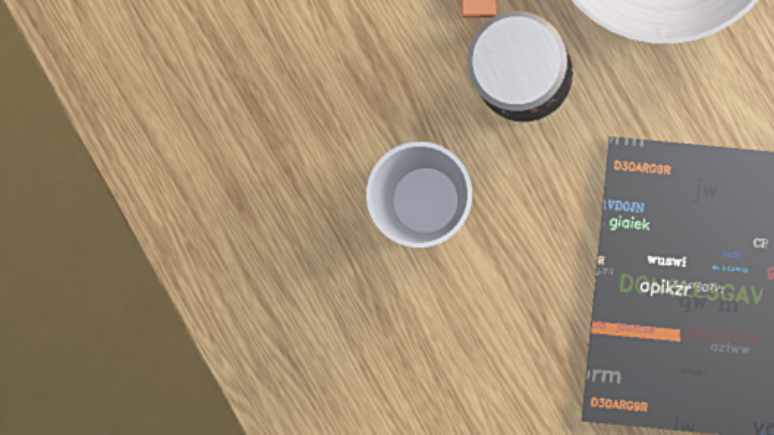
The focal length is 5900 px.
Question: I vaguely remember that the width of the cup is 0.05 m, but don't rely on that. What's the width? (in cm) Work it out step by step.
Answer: Distance: about 395.2 cm
Edge pixels: (367, 194), (471, 194)
Apparent size = 471 - 367 = 104 px
Real size = distance * apparent size / focal length = 395.2 * 104 / 5900 = 7.0 cm
